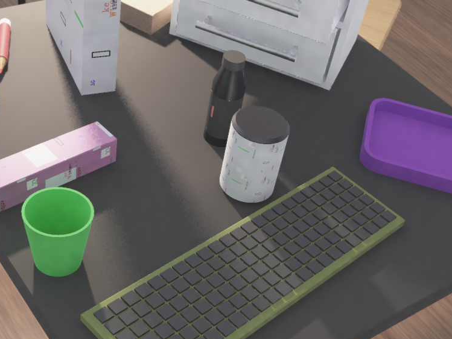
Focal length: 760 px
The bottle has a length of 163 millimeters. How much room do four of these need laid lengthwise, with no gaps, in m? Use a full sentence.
It works out to 0.652 metres.
